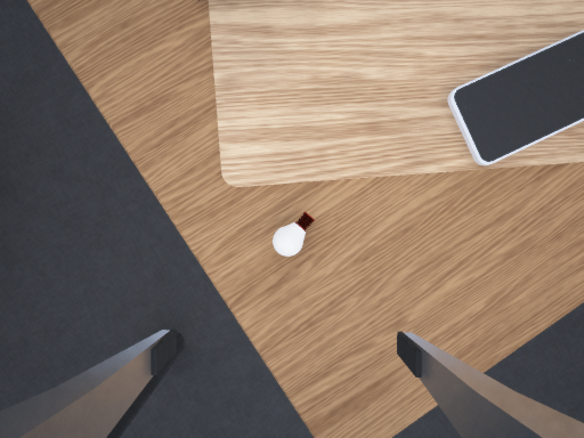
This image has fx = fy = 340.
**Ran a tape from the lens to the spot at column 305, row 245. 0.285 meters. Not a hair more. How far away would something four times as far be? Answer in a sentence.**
That would be 1.14 meters.

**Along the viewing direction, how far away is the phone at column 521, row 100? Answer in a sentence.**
It's 0.286 meters away.

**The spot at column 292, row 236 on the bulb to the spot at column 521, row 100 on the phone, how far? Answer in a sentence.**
It comes to 0.223 meters.

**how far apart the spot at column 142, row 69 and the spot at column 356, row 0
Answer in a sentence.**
It comes to 0.188 meters.

